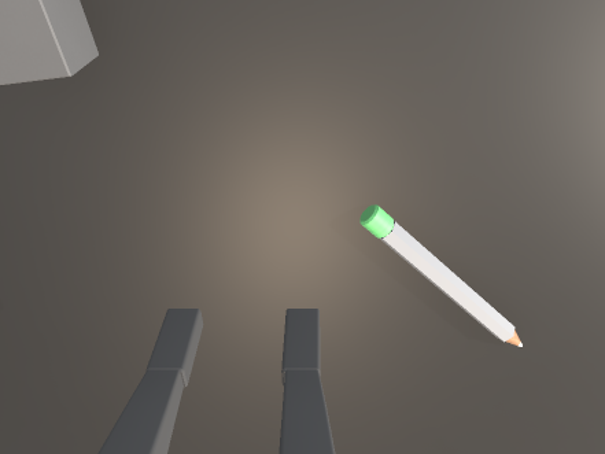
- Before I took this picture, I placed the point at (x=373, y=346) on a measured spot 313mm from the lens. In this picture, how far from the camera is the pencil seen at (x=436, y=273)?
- The camera is 266mm from the pencil seen at (x=436, y=273).
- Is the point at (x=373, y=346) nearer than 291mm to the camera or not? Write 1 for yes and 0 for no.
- 0
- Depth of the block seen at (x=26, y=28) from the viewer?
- It's 183mm away.
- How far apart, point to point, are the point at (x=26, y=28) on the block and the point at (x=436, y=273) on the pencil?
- I get 211mm.
